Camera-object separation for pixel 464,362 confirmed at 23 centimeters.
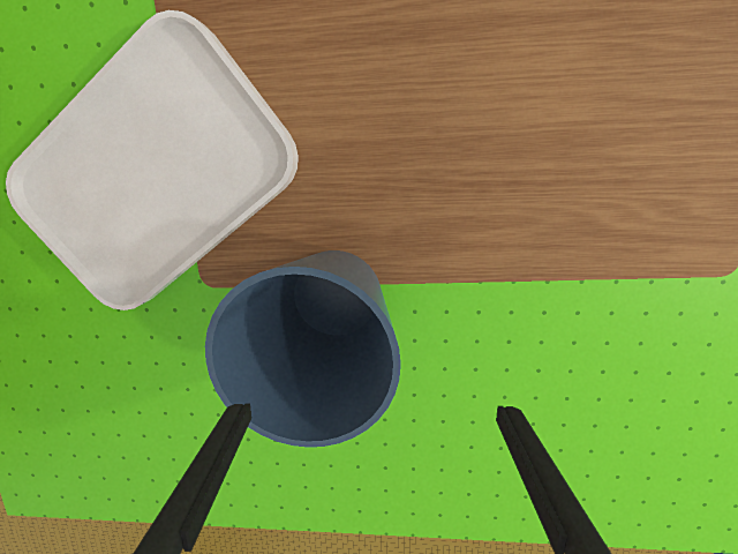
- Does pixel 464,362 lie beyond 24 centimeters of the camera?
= No.
